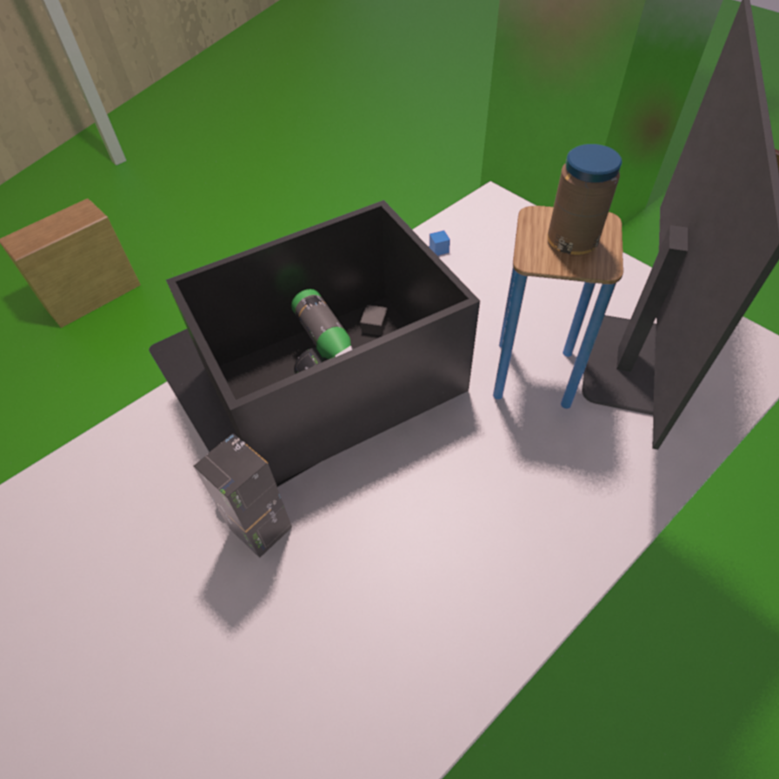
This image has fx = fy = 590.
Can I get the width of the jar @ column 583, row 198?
69 millimetres, roughly.
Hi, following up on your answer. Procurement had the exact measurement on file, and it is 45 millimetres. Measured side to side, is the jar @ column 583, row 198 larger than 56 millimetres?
no
